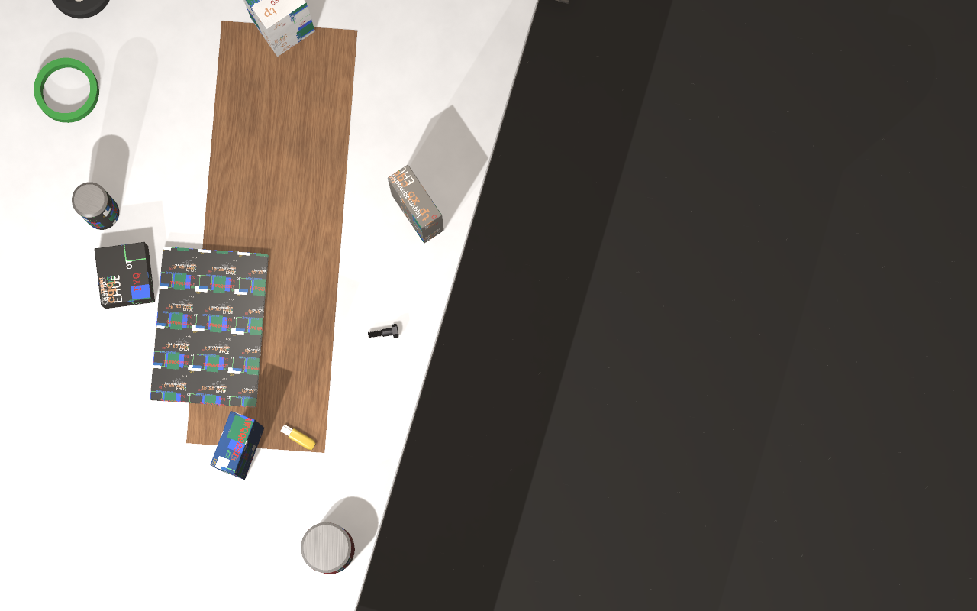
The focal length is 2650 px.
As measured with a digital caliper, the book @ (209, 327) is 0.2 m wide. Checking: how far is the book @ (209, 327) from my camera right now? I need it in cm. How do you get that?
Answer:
True span = 20.0 cm (your figure)
Edge pixels: (156, 322), (261, 331)
Apparent span = sqrt((261 - 156)^2 + (331 - 322)^2) = 105 px
Depth = focal length * true span / apparent span = 2650 * 20.0 / 105 = 504.8 cm
